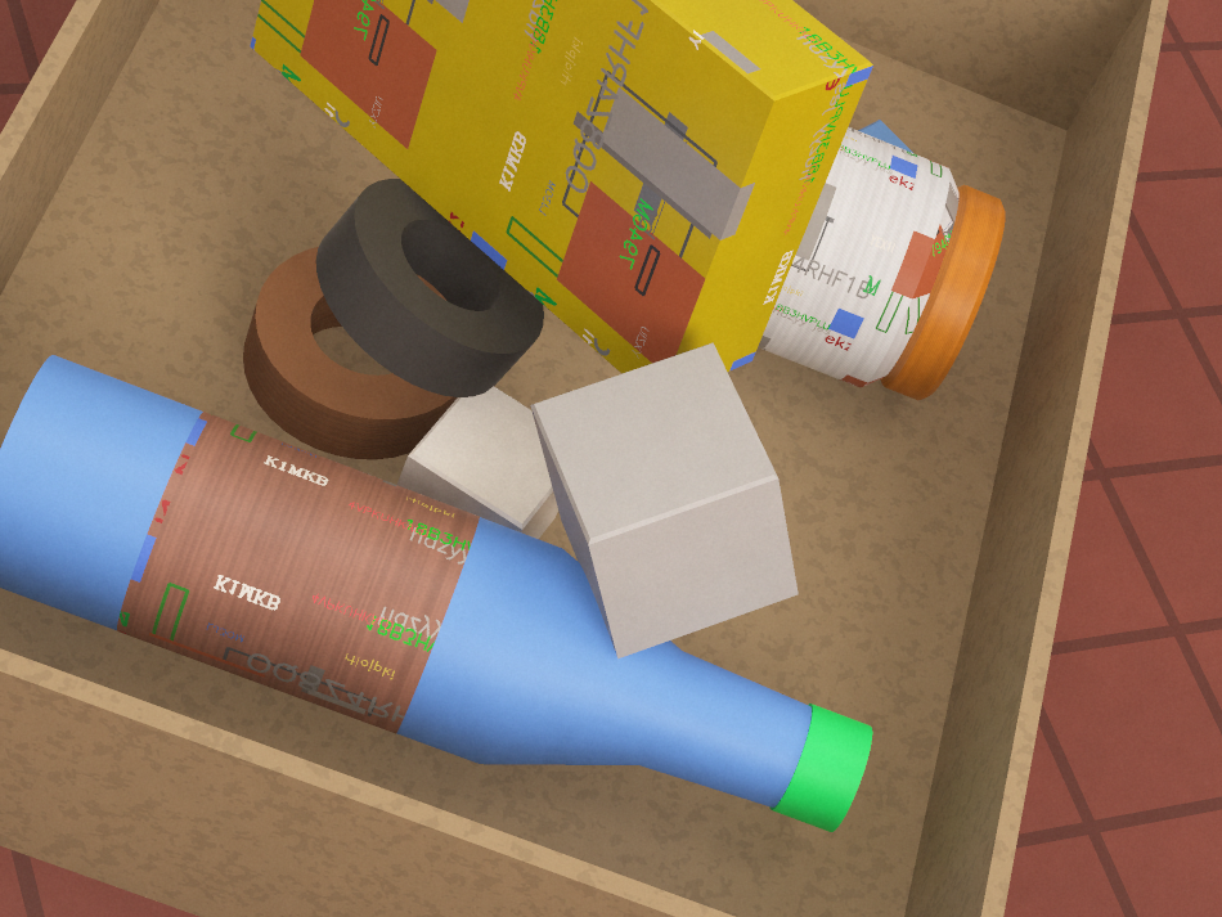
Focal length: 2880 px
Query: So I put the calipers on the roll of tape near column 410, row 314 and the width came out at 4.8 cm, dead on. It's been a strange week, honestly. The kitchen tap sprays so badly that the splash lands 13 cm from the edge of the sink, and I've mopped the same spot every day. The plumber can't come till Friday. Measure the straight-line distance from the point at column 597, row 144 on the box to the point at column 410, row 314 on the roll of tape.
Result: 5.5 cm
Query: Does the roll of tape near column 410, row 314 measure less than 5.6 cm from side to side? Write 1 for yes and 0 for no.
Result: 1
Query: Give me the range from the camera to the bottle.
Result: 57.7 cm
